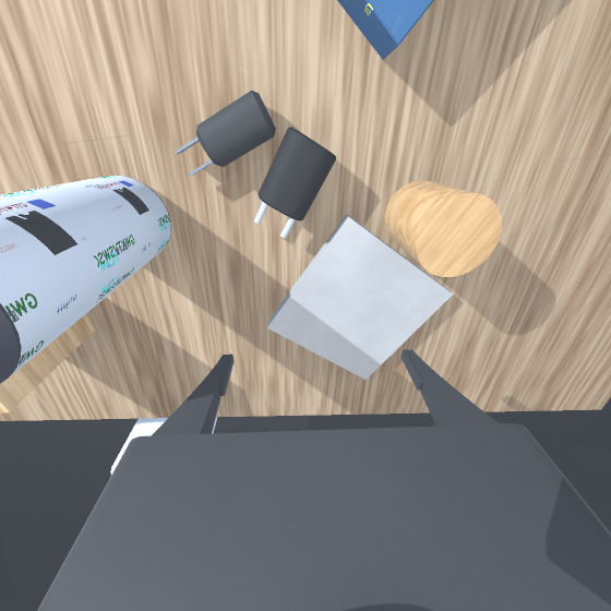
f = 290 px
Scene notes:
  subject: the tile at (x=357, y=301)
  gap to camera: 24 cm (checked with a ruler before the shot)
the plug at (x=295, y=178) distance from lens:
17.7 cm.
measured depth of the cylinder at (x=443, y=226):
16 cm.
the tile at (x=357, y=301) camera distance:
24 cm.
